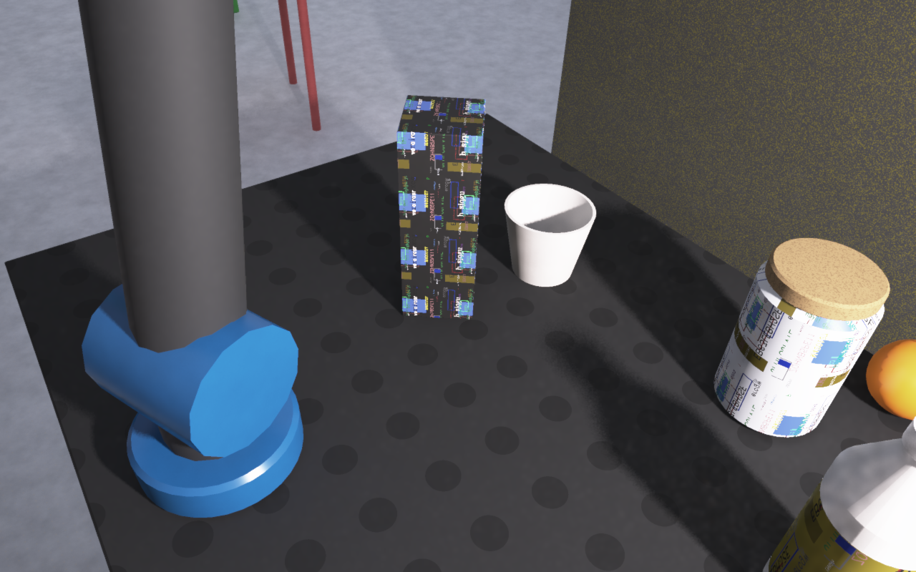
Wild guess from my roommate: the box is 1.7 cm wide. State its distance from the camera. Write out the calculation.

Physical size ~ 6.6 cm
Opposite edges: (399, 204), (478, 209)
Size in pixels = sqrt((478 - 399)**2 + (209 - 204)**2) = 79 px
Focal length ~ 670 px
Depth = focal length * physical size / size in pixels = 670 * 6.6 / 79 = 56.0 cm
